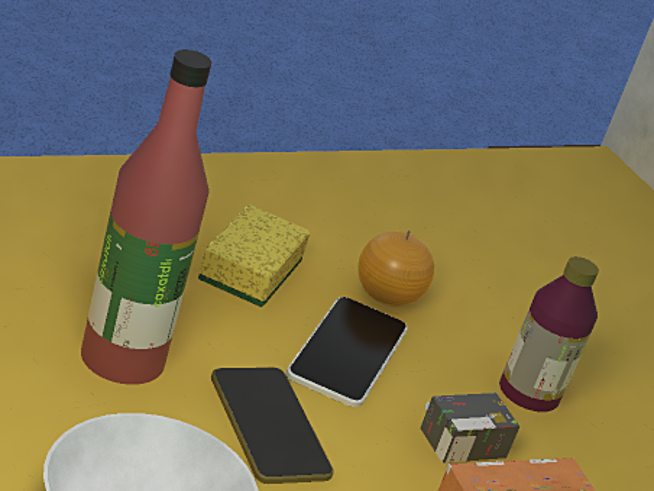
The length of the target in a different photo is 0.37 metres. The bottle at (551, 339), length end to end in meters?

0.16 metres.

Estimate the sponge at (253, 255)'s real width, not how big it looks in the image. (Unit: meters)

0.08 metres.

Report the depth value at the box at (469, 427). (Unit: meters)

1.38 metres.

